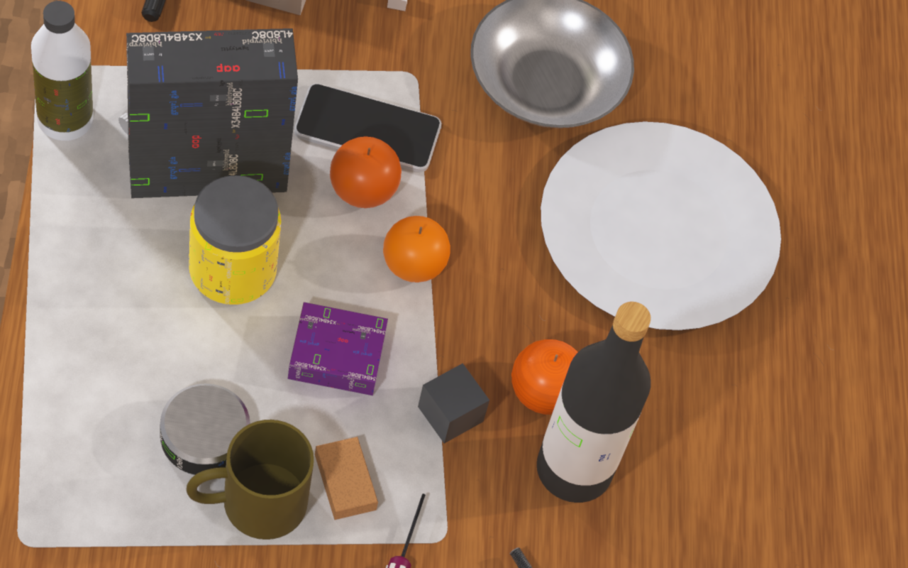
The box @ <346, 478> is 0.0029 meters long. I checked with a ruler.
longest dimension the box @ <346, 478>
I think there's been a mix-up: it looks like 0.07 meters, not 0.0029 meters.
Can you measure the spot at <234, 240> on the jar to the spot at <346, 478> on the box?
0.25 meters
